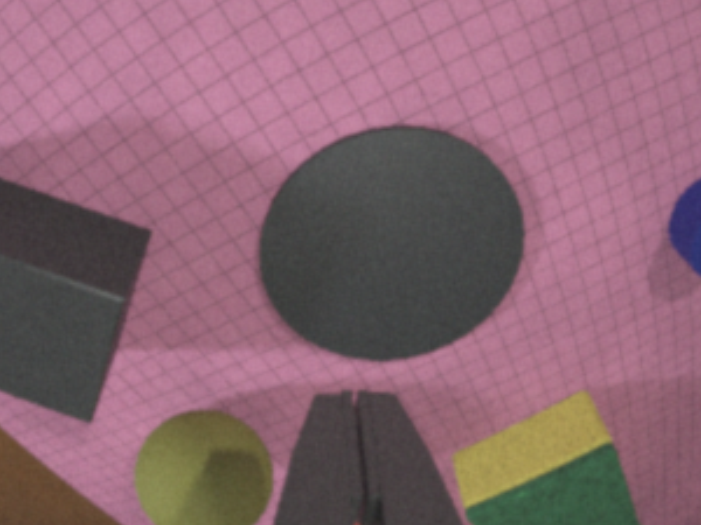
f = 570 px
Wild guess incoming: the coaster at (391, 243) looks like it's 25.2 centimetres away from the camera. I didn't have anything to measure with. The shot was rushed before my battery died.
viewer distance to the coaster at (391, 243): 18.8 centimetres
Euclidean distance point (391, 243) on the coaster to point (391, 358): 5.1 centimetres
